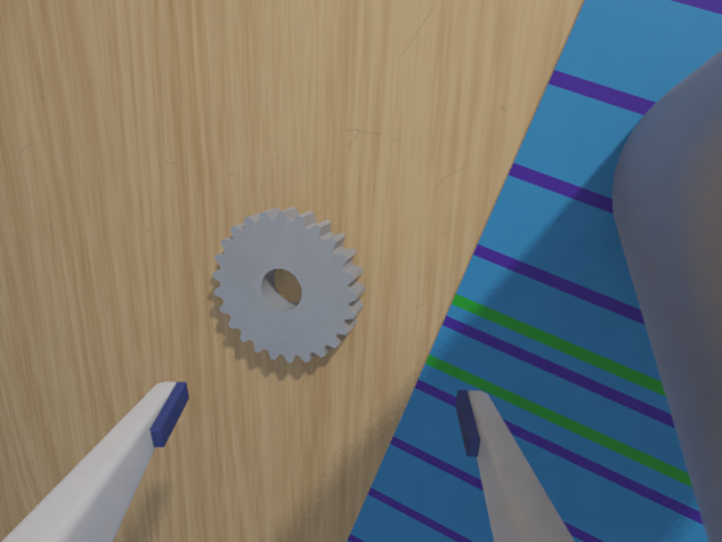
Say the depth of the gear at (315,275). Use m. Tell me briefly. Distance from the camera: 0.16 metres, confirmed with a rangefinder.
That's given as 0.16 m.

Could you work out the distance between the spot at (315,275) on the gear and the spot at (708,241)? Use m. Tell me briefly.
0.131 m

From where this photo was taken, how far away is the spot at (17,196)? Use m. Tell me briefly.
The camera is 0.205 m from the spot at (17,196).

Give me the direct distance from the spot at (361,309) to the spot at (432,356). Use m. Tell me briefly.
0.029 m

